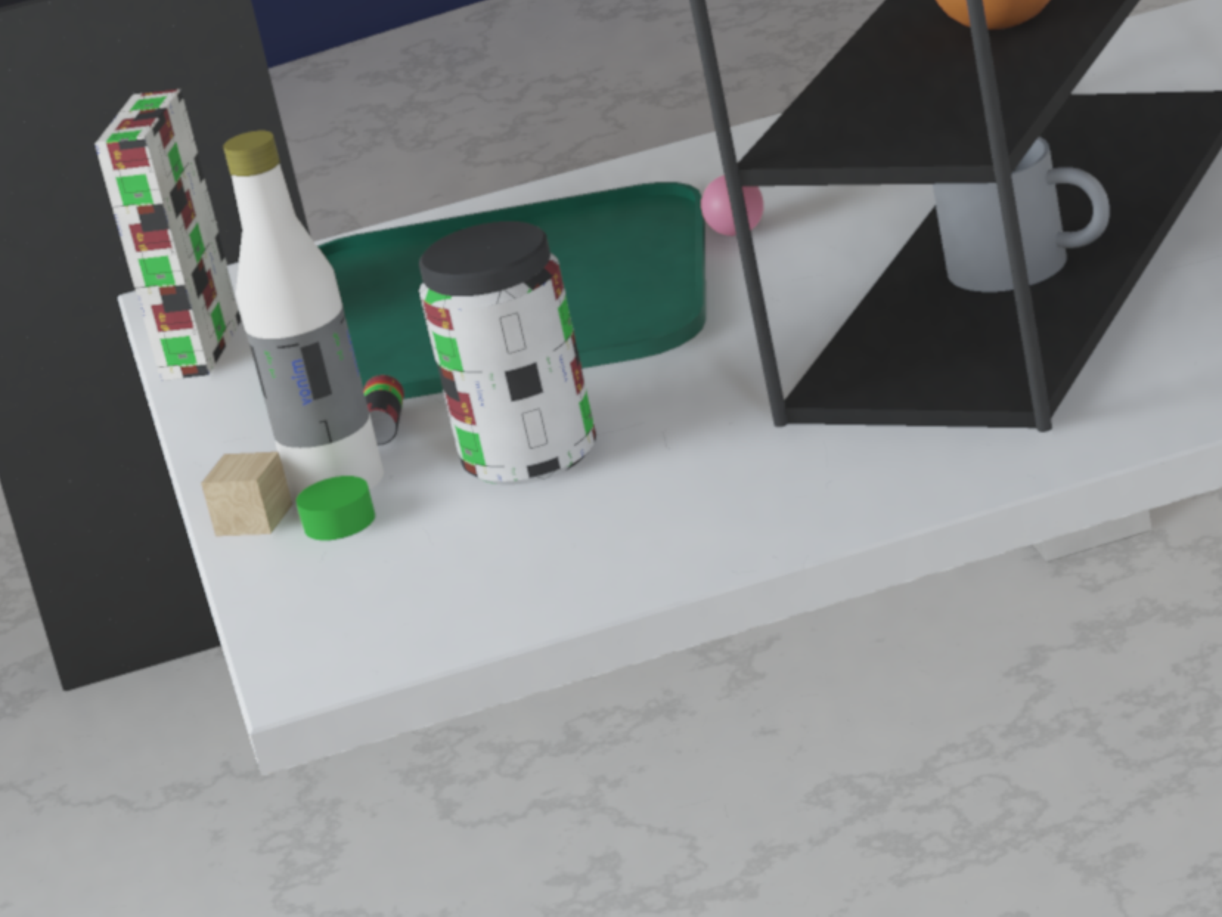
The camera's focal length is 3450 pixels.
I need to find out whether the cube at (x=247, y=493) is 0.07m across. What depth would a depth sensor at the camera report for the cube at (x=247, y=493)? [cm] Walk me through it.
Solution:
Actual span ~ 5.1 cm
Endpoints: (205, 496), (289, 491)
Span in the image = sqrt((289 - 205)**2 + (496 - 491)**2) = 84 px
Depth = focal length * actual span / span in the image = 3450 * 5.1 / 84 = 209.5 cm
